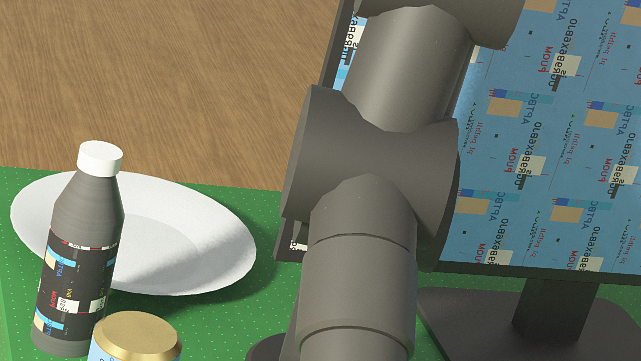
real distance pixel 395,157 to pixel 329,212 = 53 mm
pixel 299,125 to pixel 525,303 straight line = 367 mm
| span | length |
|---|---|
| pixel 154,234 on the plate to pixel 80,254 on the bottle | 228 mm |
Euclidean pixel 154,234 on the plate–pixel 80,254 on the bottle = 228 mm
